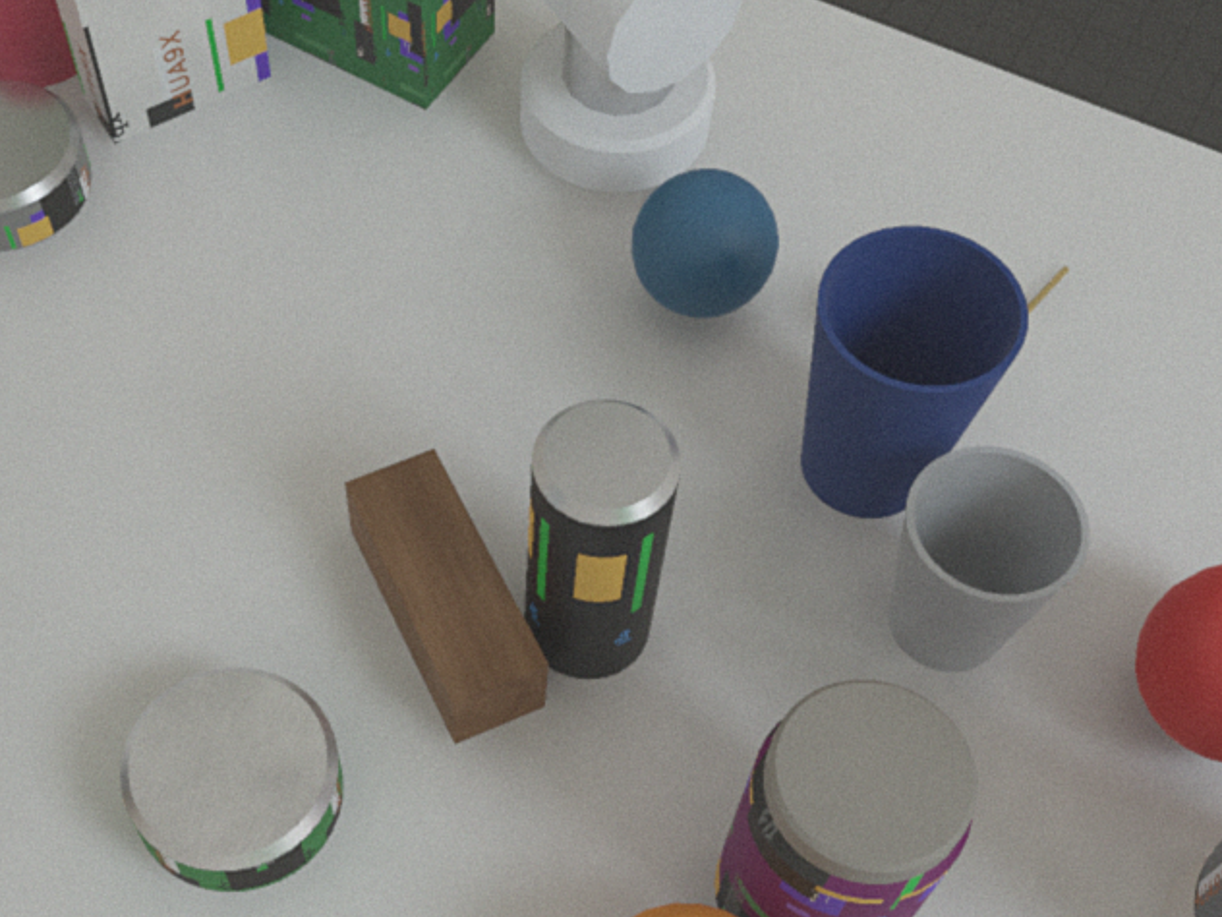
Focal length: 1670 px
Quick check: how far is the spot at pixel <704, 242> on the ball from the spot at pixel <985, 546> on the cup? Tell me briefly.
roughly 17.8 cm
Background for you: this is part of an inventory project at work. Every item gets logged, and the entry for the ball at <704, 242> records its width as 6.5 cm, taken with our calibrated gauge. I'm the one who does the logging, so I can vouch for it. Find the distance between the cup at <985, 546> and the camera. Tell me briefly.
Depth: 69.9 cm.
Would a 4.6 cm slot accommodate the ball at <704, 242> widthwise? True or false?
False
